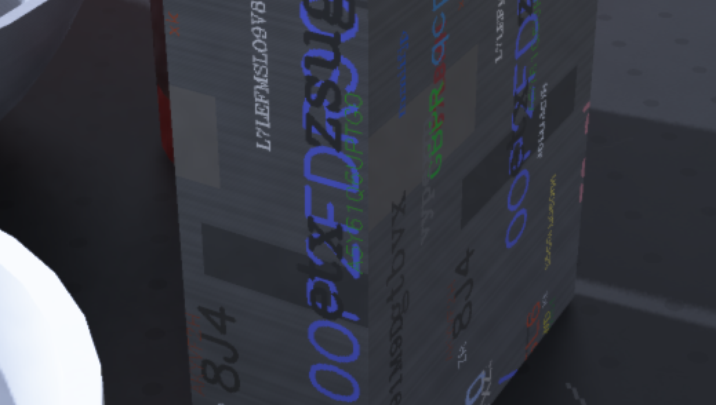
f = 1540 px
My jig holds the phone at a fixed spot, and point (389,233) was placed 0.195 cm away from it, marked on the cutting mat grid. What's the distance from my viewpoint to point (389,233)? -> 0.195 cm can't be right. It looks like about 0.195 meters.
